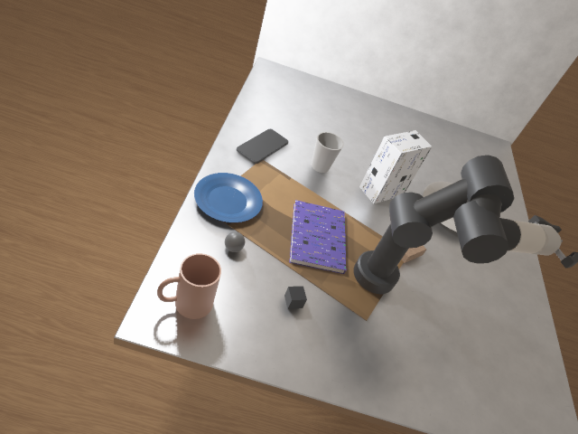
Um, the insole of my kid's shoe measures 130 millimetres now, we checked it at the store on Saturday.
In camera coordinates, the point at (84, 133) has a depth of 2355 millimetres.
